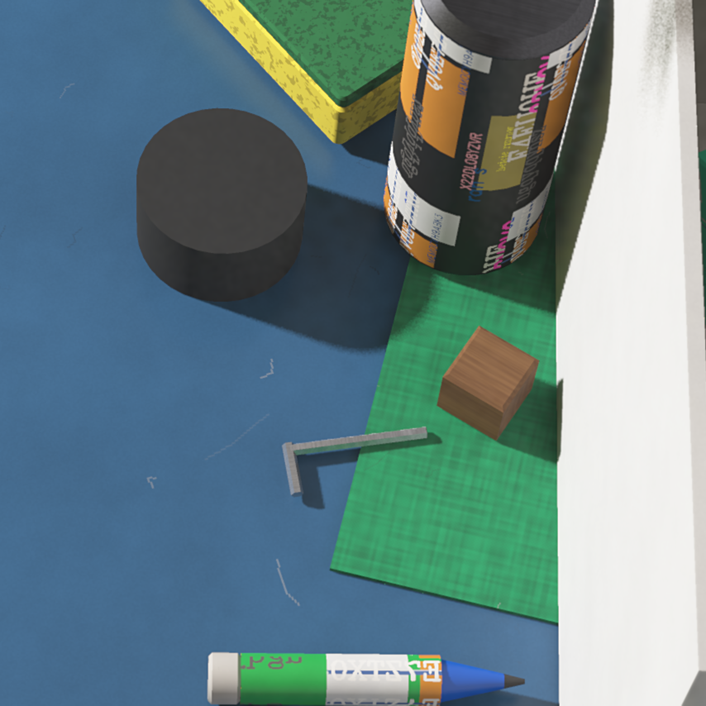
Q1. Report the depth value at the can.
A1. 0.793 m.

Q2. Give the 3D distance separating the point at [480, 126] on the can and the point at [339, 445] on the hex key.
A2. Just about 0.116 m.

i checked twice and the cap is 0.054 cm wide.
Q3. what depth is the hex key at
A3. 0.839 m or so.

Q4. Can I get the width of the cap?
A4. I think there's been a mix-up: it looks like 0.054 m, not 0.054 cm.

